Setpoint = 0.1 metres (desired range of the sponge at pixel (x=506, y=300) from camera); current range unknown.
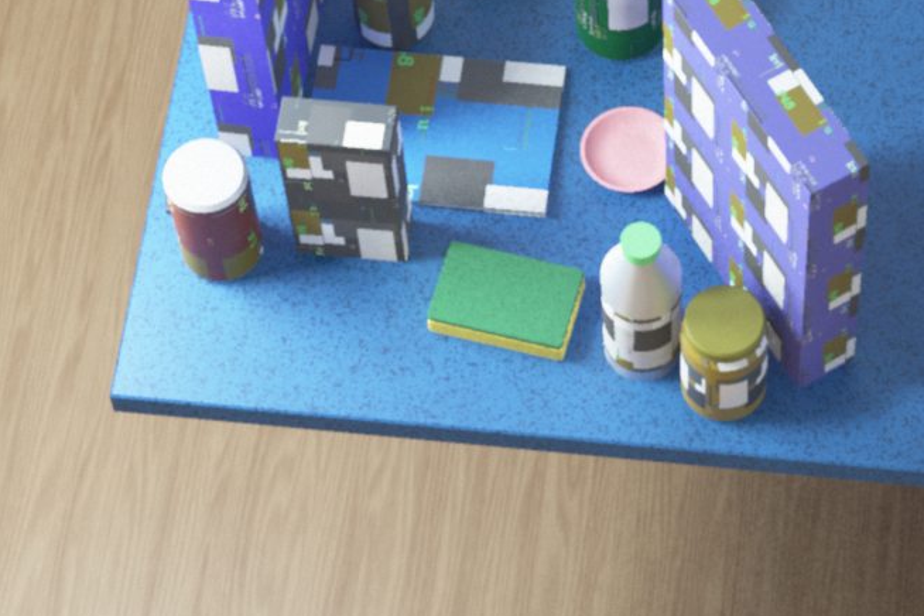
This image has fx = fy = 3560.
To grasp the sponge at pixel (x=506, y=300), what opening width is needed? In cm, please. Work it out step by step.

Depth ≈ 281.2 cm
Edges: (495, 346), (516, 255)
Size in the image = √((516 - 495)² + (346 - 255)²) = 93 px
True size = depth × size in the image / focal length = 281.2 × 93 / 3560 = 7.3 cm
